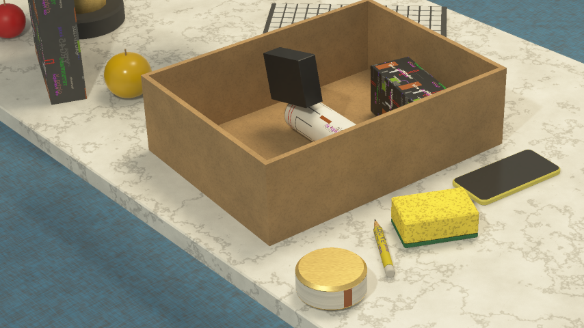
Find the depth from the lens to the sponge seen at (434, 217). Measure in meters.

1.55

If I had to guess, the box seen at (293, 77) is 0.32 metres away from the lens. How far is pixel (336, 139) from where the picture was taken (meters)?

1.57

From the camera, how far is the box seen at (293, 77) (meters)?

1.73

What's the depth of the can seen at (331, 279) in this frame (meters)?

1.46

